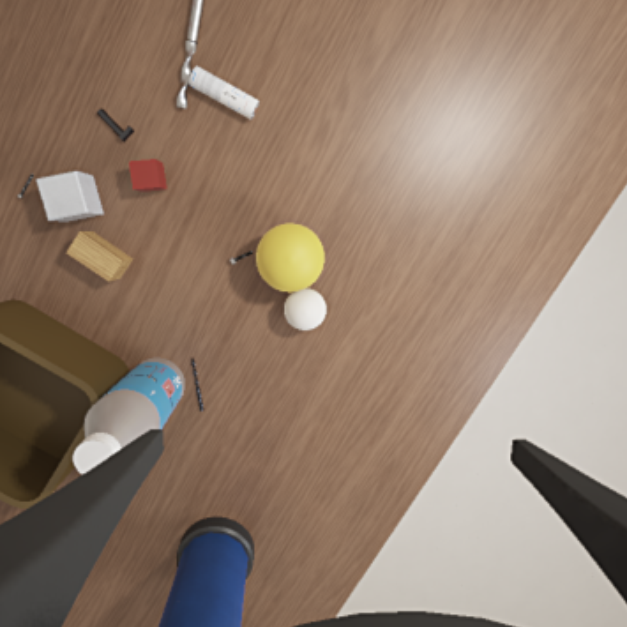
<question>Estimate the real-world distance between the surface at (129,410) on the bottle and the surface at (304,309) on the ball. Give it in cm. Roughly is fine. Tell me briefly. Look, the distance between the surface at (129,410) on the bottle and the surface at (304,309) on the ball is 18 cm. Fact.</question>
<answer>You said it's 18 cm.</answer>
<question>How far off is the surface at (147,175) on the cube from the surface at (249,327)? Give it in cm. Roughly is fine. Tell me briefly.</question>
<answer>Straight line: 18 cm.</answer>
